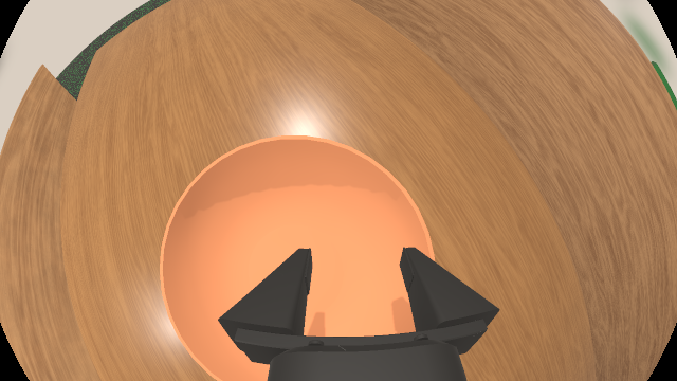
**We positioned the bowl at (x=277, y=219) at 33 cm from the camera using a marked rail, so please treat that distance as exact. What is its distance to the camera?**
33 cm.

